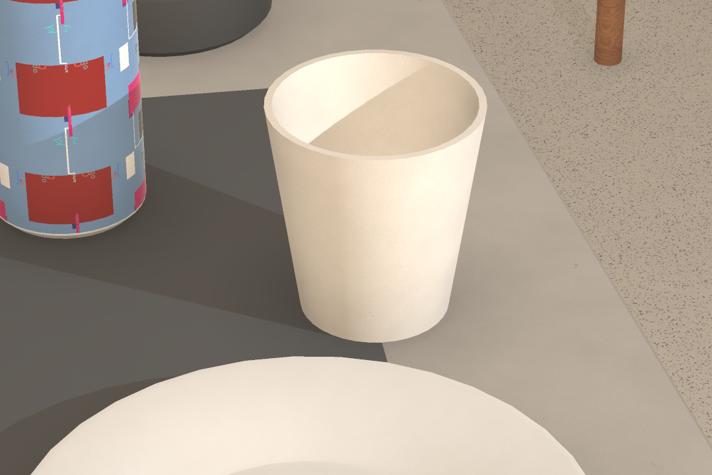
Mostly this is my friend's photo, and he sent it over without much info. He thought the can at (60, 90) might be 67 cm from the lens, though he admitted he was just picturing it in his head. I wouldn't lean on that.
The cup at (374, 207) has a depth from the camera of 91.6 cm.
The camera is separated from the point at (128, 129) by 101.1 cm.
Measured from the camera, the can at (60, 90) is 98.2 cm away.
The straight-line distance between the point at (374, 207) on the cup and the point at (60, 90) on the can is 14.9 cm.
